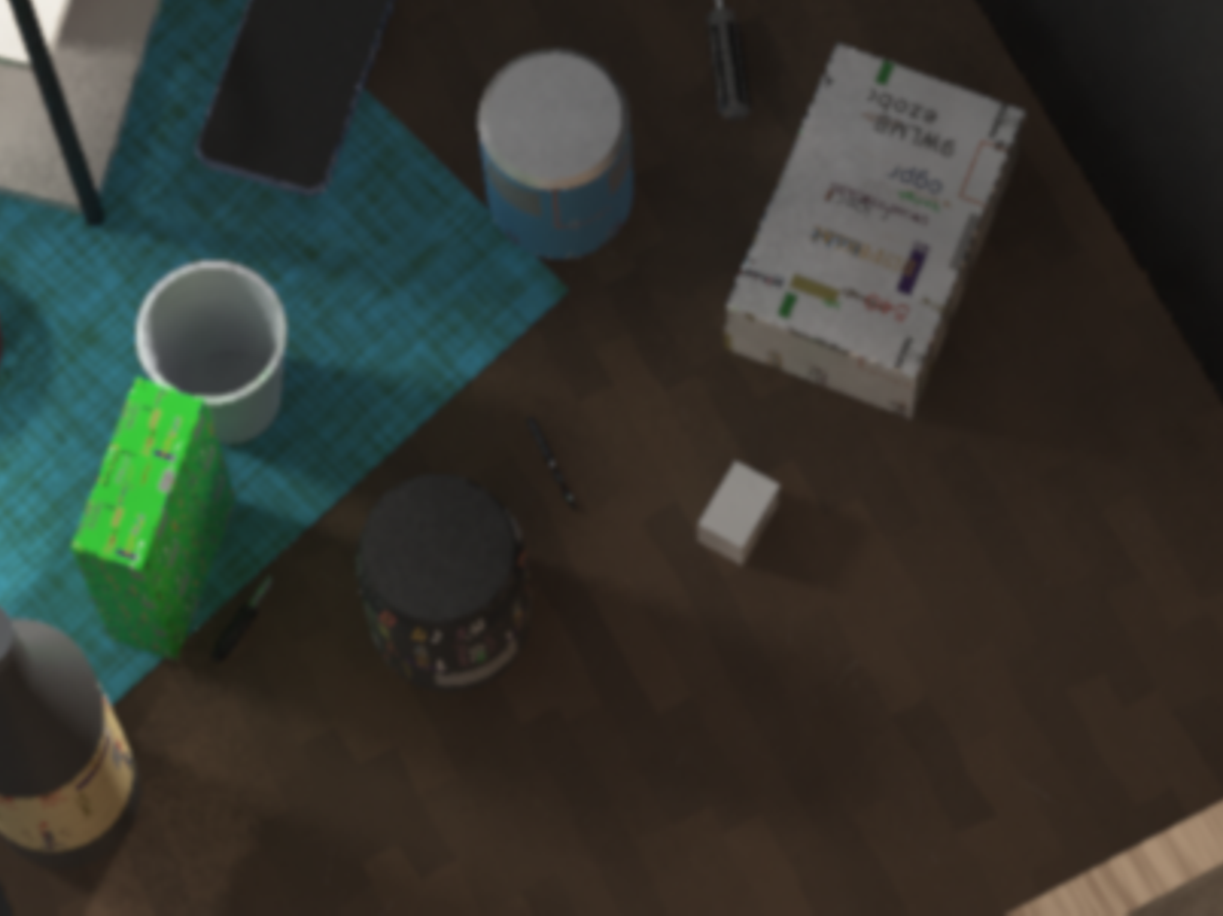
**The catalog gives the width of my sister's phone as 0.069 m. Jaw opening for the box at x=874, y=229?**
For the box at x=874, y=229, the width is 0.1 m.

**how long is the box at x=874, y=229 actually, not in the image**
The true length of the box at x=874, y=229, not its pixel size, is 0.16 m.

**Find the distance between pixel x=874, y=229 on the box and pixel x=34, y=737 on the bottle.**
The distance from pixel x=874, y=229 on the box to pixel x=34, y=737 on the bottle is 0.51 m.

